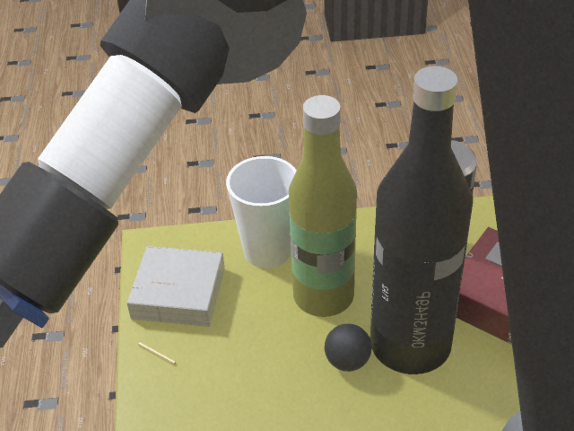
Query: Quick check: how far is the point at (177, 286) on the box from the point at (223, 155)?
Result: 127.9 centimetres.
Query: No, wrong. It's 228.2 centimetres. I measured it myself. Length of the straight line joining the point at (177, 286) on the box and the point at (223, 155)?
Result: 228.2 centimetres.
